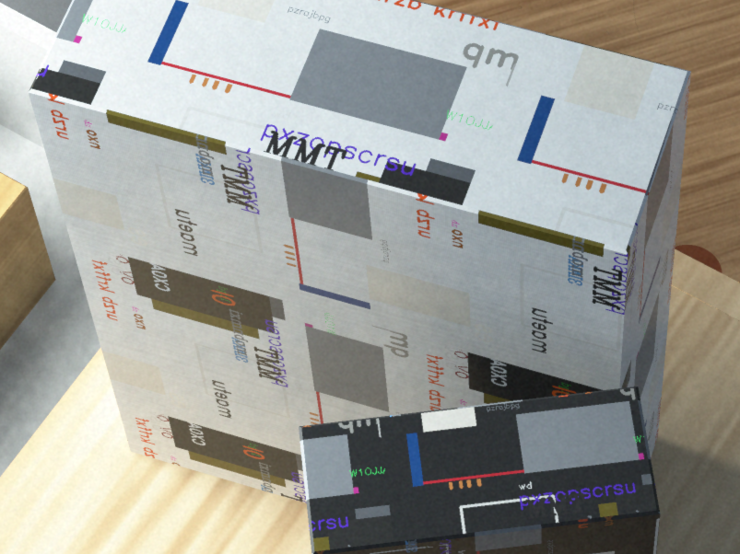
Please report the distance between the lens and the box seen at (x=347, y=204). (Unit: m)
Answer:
0.724 meters.
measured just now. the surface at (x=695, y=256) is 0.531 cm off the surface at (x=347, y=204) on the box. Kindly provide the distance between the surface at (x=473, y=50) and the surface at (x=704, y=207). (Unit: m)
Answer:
0.675 meters.
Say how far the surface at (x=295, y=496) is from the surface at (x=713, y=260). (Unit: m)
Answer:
0.38 meters.
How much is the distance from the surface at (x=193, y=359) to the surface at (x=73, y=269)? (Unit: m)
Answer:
0.261 meters.
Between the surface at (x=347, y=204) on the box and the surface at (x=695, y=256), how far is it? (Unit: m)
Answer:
0.531 cm can't be right. It looks like about 0.531 meters.
